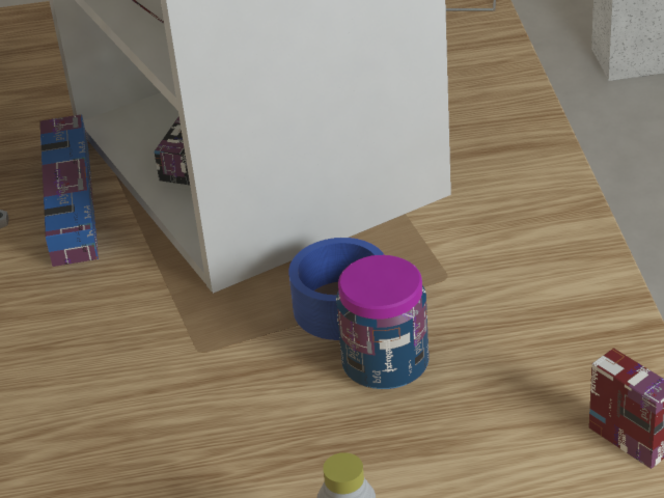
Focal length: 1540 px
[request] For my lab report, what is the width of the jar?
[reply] 0.08 m
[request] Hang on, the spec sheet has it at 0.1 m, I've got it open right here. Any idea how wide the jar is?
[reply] 0.1 m
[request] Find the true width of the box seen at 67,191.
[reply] 0.06 m
